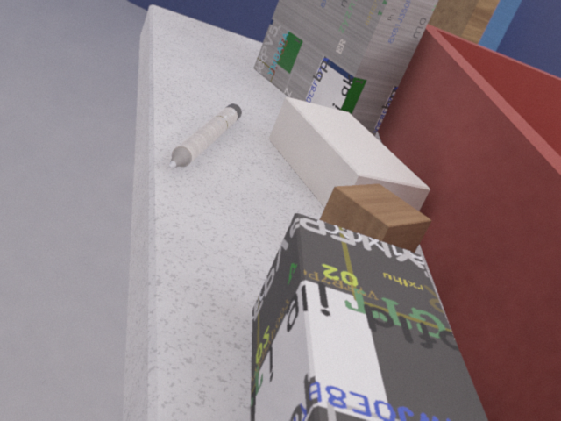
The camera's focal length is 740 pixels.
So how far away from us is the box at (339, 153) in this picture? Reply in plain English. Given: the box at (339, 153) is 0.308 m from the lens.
According to the information above, 0.308 m.
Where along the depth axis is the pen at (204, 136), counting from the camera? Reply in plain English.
It's 0.31 m away.
